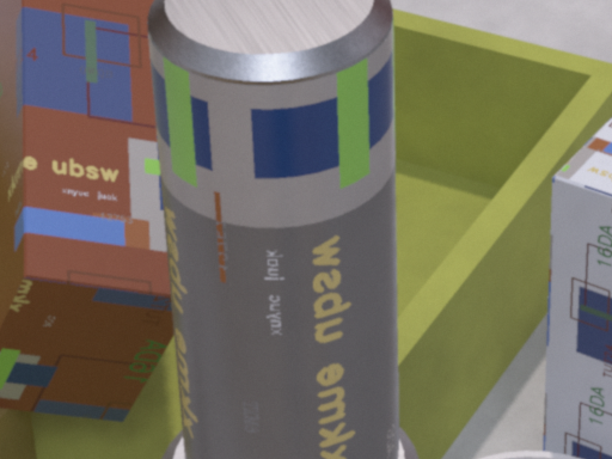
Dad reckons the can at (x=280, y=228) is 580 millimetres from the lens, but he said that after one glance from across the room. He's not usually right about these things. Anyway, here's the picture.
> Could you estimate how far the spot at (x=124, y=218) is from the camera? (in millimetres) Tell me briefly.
843 millimetres, roughly.
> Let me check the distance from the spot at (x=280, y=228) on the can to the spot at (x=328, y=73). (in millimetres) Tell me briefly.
Around 39 millimetres, point to point.
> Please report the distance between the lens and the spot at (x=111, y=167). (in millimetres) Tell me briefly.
Roughly 854 millimetres from the viewpoint.
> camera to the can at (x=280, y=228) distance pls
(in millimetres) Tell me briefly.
512 millimetres, roughly.
